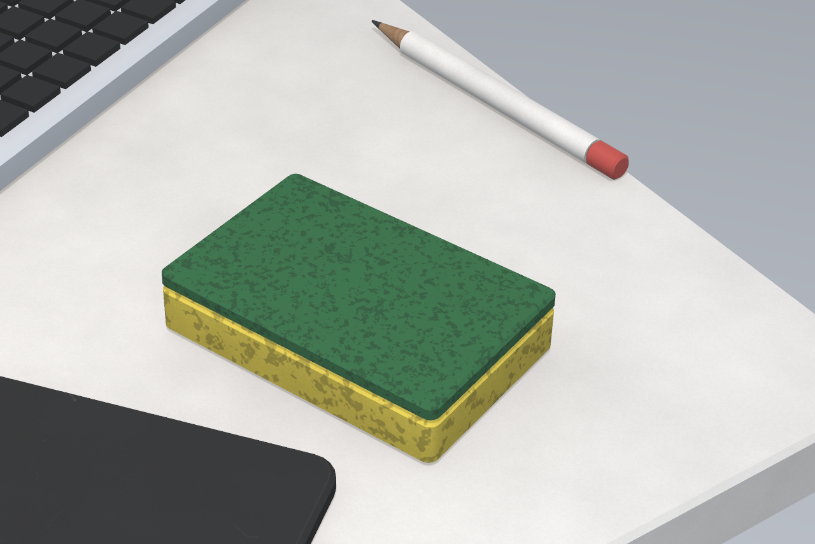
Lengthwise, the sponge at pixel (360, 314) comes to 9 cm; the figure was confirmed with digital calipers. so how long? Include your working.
Real span = 9.0 cm, as given
There's nothing to calculate: the length is 9.0 cm.
